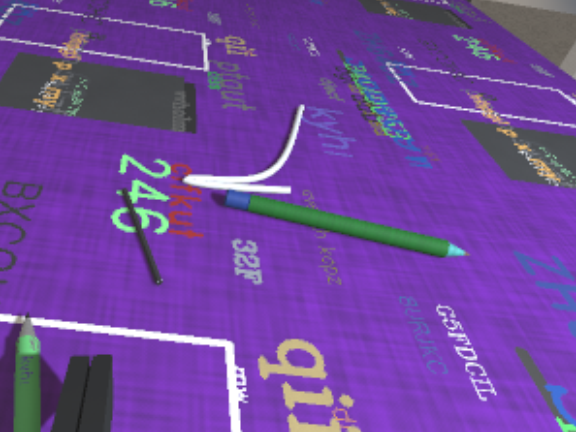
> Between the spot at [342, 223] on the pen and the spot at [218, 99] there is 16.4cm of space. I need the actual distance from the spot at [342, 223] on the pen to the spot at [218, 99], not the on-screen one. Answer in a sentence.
As the crow flies, the spot at [342, 223] on the pen to the spot at [218, 99] is 16.4cm.
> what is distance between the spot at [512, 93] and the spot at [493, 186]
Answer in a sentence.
The distance from the spot at [512, 93] to the spot at [493, 186] is 21.6cm.
